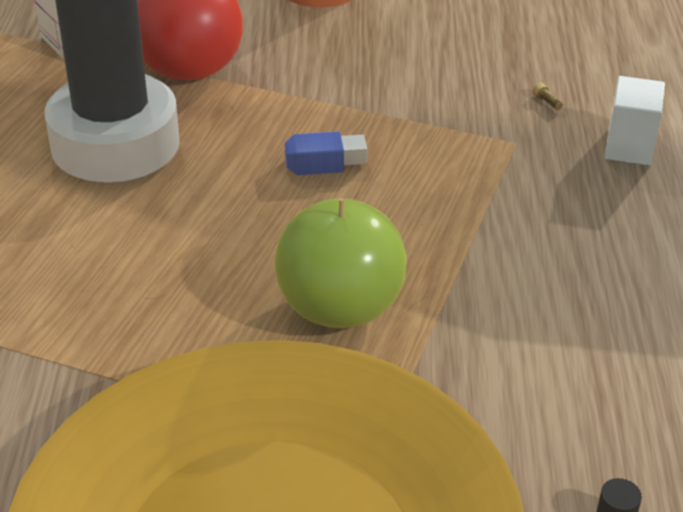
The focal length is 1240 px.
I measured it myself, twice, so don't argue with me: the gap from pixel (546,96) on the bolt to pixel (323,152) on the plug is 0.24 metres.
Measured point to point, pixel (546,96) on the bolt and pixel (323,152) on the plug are 0.24 metres apart.
